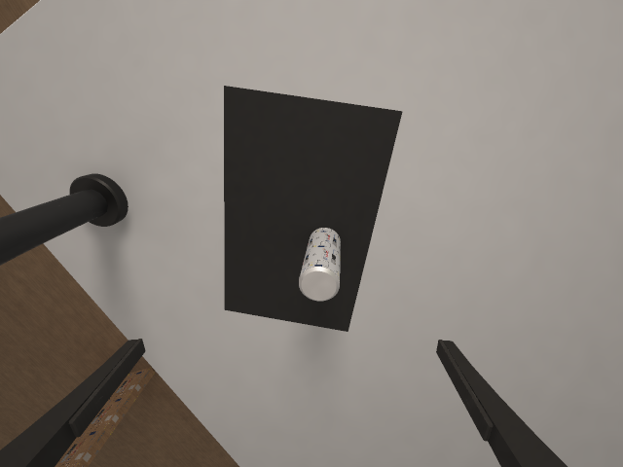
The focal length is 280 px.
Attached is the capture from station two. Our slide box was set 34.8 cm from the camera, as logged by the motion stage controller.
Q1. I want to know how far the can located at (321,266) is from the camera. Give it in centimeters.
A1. 34.7

